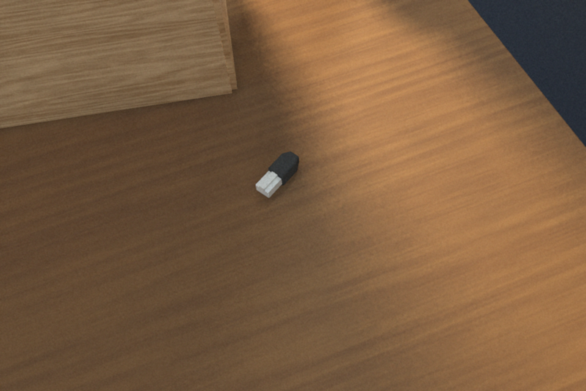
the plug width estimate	1.6 cm
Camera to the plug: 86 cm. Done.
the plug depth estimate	86 cm
